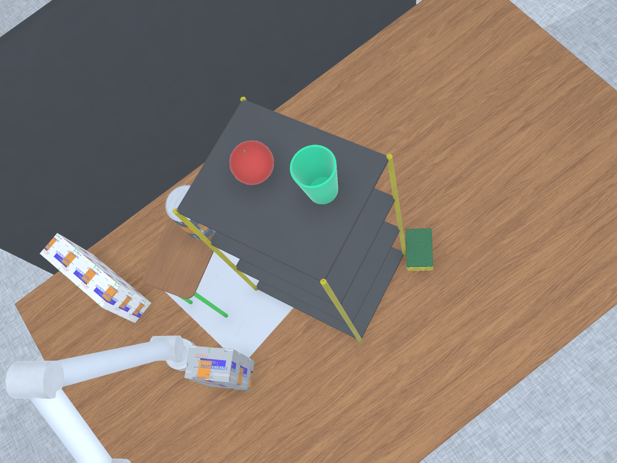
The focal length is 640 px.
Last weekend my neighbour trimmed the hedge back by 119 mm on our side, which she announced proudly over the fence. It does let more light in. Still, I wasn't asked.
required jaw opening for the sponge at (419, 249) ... 55 mm.
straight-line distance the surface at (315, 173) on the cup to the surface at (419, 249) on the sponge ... 500 mm.
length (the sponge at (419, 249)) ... 94 mm.
